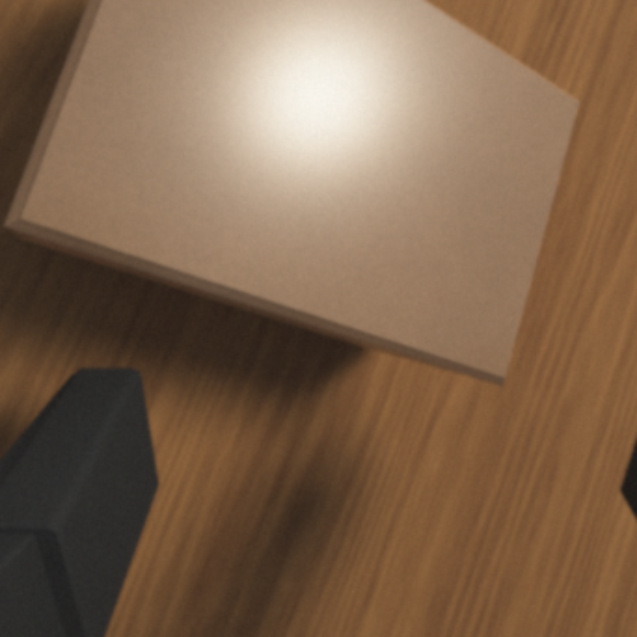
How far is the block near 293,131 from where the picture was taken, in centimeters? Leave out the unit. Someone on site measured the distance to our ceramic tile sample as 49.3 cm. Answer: 7.6
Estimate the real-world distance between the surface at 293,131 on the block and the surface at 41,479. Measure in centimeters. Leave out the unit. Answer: 5.2
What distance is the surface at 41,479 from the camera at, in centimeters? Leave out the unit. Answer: 6.6
